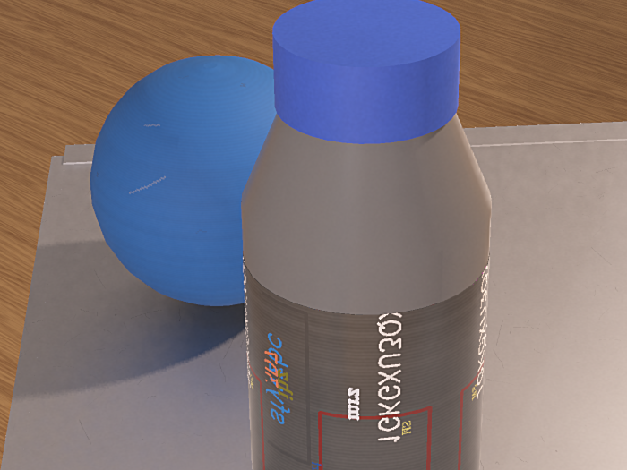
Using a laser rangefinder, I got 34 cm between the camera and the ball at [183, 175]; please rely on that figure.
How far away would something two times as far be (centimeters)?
68cm

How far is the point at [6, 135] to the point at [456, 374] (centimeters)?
roughly 141.5cm

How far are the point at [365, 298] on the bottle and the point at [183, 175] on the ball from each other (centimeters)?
roughly 9.1cm

